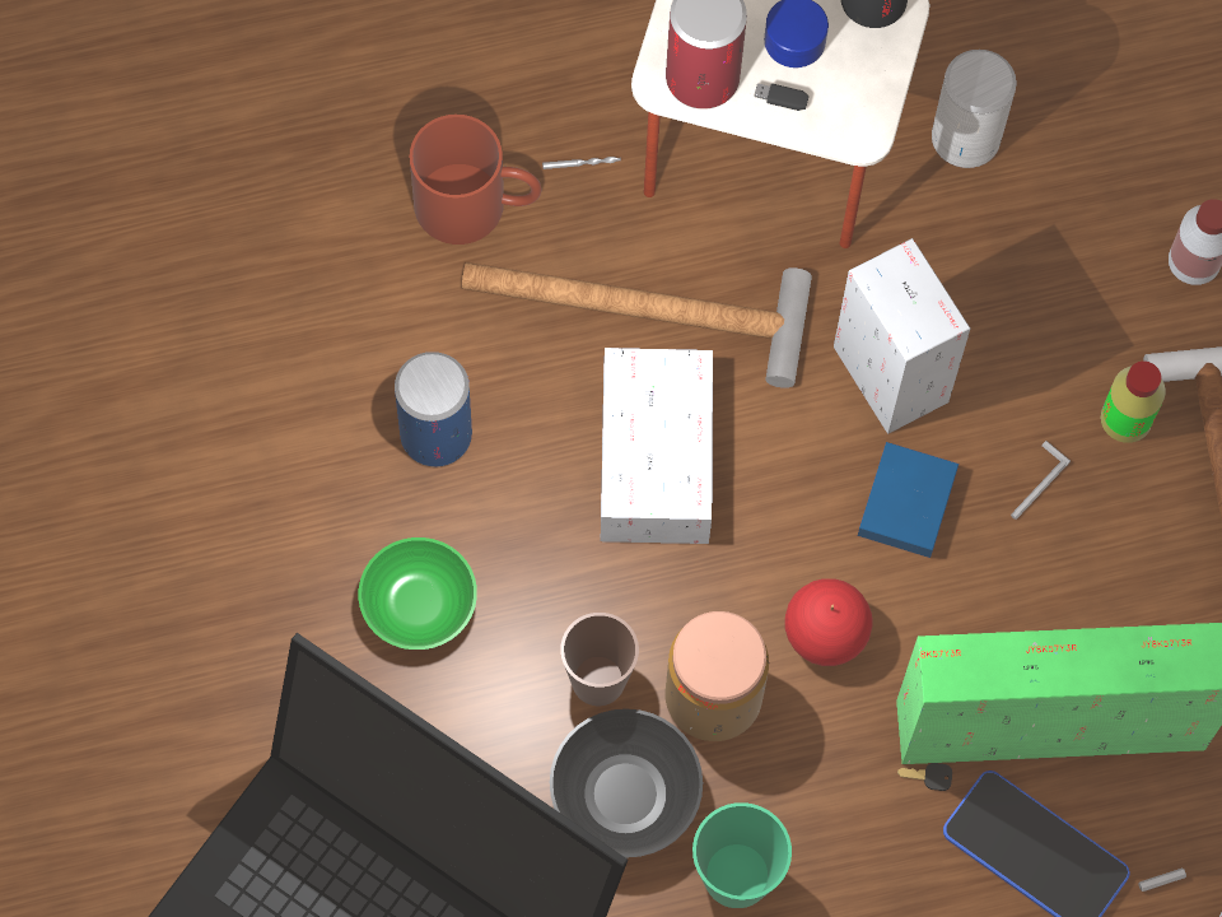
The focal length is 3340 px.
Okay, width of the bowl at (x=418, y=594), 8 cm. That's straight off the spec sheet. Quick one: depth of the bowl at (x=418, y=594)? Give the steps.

Physical span = 8.0 cm (as stated)
Edges: (359, 593), (476, 593)
Apparent span = 476 - 359 = 117 px
Depth = focal length · physical span / apparent span = 3340 · 8.0 / 117 = 228.4 cm
